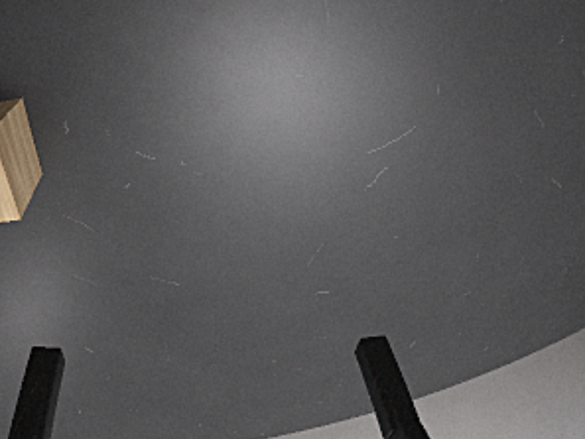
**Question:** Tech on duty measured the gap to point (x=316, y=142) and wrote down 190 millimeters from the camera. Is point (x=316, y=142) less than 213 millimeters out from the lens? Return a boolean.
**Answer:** true

